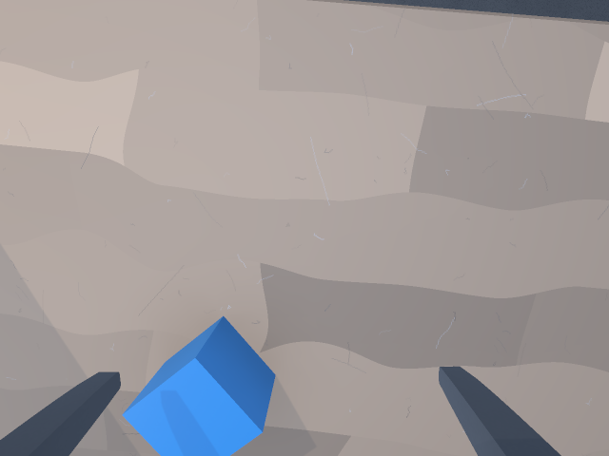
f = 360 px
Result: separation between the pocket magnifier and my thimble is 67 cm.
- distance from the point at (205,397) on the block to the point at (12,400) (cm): 12.6
